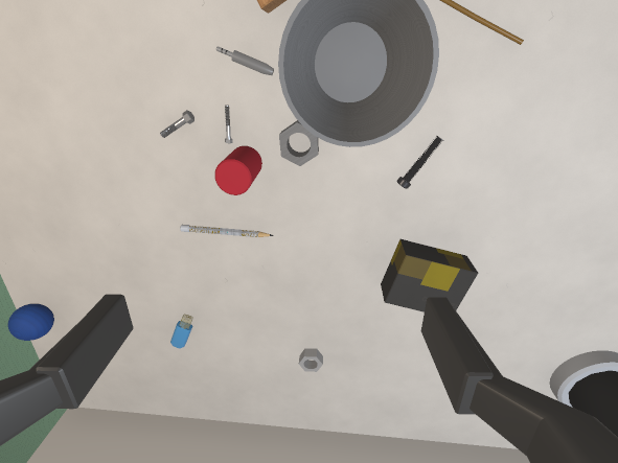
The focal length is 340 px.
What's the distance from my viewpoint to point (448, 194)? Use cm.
32

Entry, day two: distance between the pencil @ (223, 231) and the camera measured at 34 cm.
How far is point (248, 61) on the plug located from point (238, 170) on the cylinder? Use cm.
8.6

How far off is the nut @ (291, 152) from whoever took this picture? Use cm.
29.5

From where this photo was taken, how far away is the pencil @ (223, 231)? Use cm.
34

